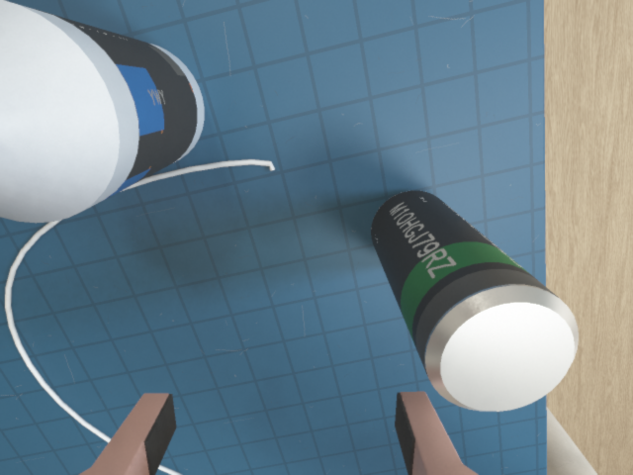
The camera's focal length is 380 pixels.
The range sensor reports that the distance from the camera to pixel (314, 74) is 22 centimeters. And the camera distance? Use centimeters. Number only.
22

